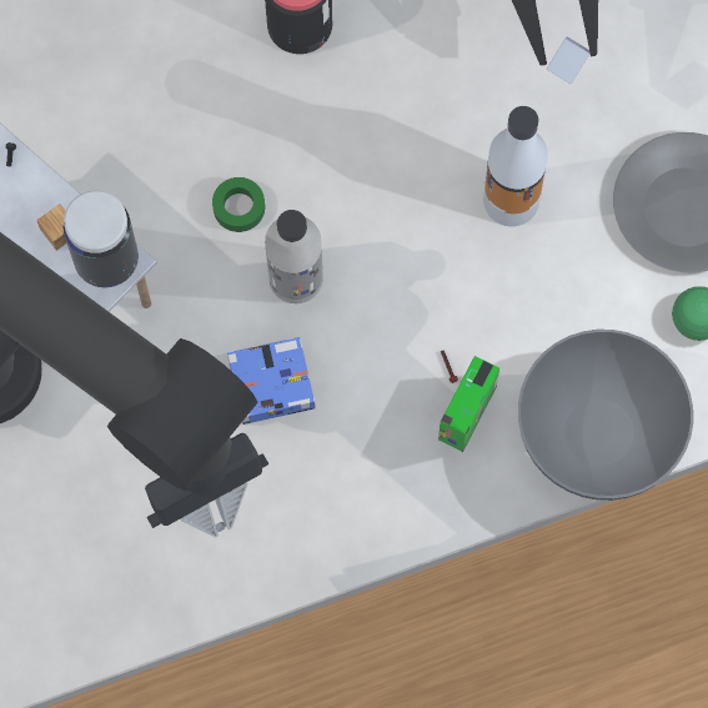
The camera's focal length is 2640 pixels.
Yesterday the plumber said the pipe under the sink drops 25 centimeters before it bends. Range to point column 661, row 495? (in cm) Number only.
351
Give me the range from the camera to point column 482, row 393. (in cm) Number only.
269
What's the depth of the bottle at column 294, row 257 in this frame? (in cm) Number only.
267
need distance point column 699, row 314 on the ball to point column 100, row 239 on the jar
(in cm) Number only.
64
